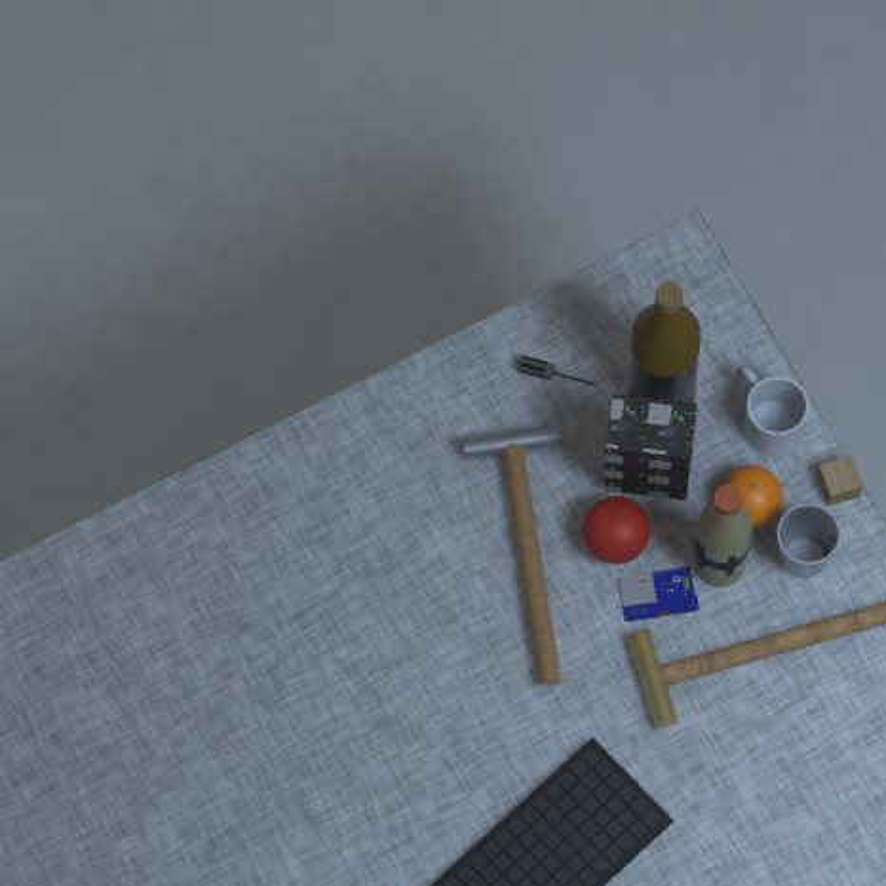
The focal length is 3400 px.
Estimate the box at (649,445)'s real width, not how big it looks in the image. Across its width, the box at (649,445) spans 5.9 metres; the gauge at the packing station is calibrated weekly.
That 5.9 metres doesn't fit this picture. I'd estimate 0.09 metres.
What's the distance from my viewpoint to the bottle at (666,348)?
3.73 metres.
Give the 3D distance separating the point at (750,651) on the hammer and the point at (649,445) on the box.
0.26 metres.
